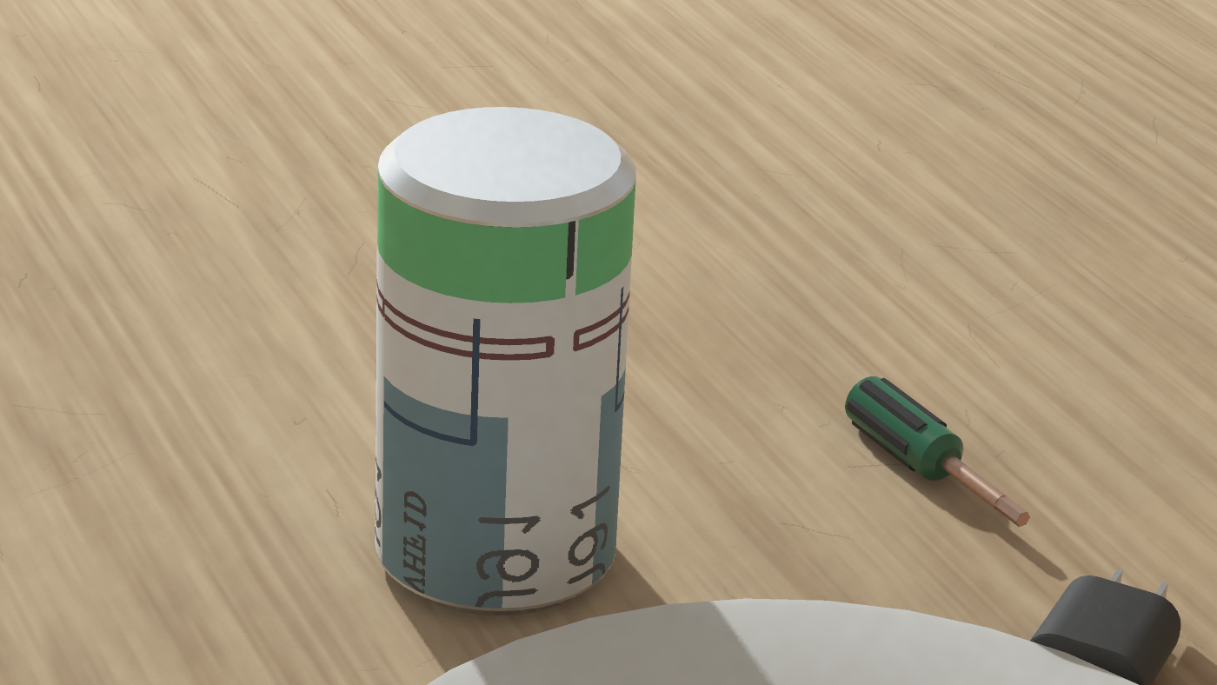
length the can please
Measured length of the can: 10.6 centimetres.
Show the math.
Physical span = 10.6 cm (given)
So the length is 10.6 cm.
